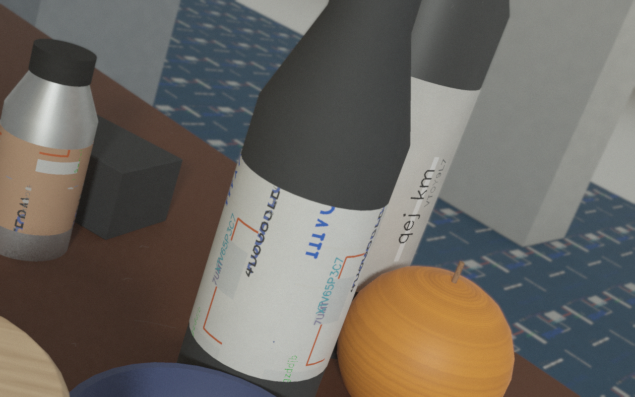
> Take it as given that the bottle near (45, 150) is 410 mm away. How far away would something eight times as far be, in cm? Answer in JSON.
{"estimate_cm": 328}
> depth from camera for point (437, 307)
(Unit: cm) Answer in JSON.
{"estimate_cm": 36.6}
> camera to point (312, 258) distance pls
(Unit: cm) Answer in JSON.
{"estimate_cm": 31.1}
